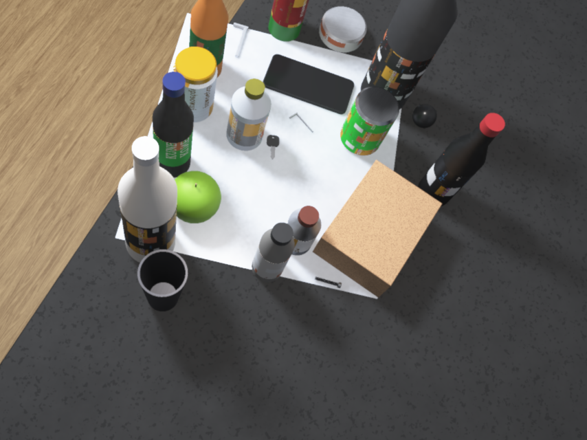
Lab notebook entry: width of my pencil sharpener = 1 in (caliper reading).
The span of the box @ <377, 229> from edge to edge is 5 in.
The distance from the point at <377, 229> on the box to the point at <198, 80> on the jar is 14.1 in.
